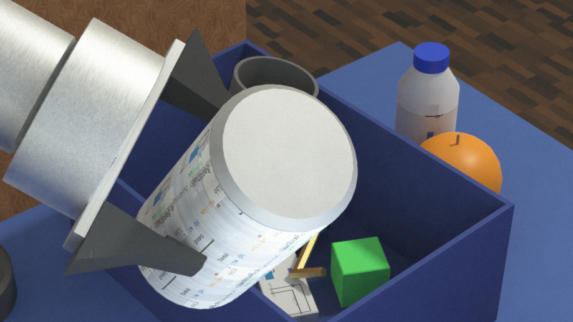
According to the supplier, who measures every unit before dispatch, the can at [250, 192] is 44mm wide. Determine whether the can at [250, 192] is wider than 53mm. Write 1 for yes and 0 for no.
0
